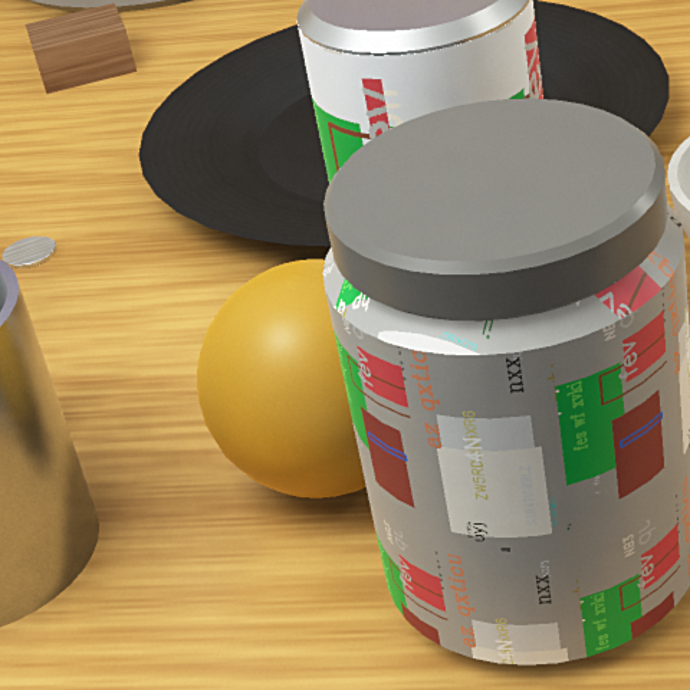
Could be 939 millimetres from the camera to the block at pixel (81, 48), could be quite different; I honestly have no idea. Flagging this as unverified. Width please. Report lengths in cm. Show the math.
Depth ~ 70.8 cm
Opposite edges: (37, 59), (126, 36)
Apparent size = sqrt((126 - 37)**2 + (59 - 36)**2) = 92 px
Focal length ~ 1610 px
Physical size = depth * apparent size / focal length = 70.8 * 92 / 1610 = 4.0 cm
